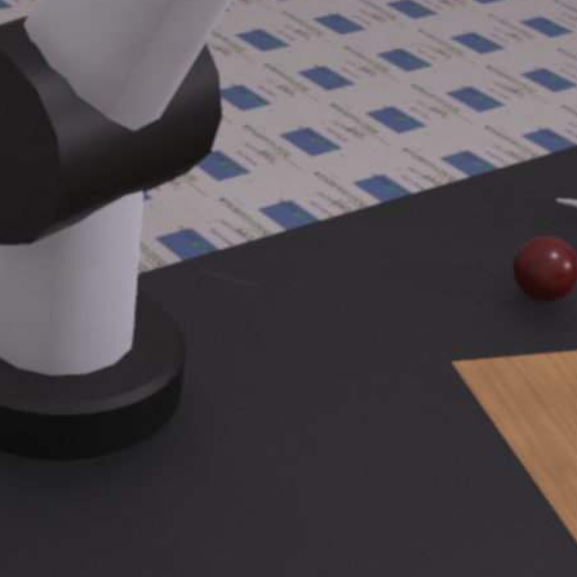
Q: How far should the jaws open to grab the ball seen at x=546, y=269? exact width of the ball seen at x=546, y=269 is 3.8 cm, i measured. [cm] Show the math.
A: Real size = 3.8 cm (as stated)
So the width is 3.8 cm.
